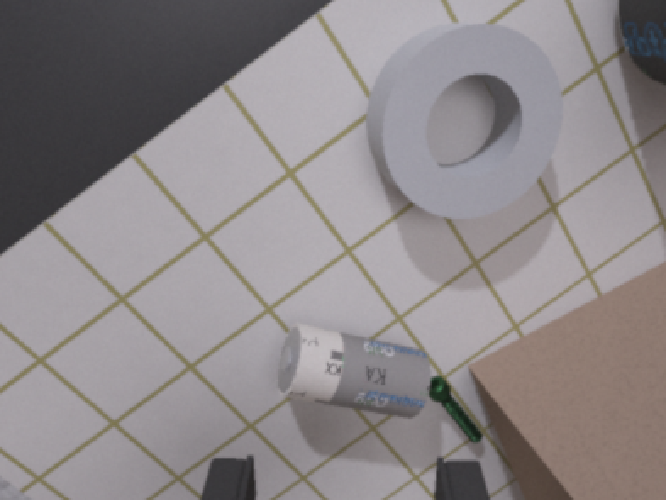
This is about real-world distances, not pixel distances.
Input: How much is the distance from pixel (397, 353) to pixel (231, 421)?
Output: 7 cm
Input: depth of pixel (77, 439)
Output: 22 cm
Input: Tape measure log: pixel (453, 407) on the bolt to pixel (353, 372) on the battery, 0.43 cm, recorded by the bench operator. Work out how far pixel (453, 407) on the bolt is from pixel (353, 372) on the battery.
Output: That 0.43 cm doesn't fit this picture. I'd estimate 6 cm.
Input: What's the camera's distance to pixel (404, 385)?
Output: 21.2 cm
